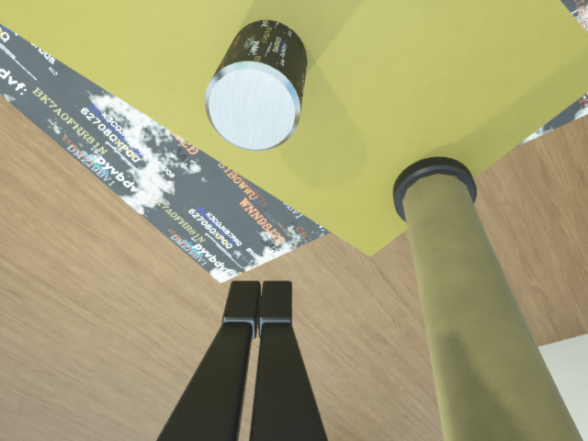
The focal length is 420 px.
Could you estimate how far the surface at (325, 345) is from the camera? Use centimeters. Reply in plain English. The camera sees the surface at (325, 345) at a depth of 189.7 centimetres.
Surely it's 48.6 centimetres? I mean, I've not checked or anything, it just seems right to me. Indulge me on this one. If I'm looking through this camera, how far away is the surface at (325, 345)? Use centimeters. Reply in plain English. The distance from the camera to the surface at (325, 345) is 189.7 centimetres.
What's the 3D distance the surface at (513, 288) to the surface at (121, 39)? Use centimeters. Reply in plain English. The segment joining the surface at (513, 288) and the surface at (121, 39) has a length of 157.2 centimetres.
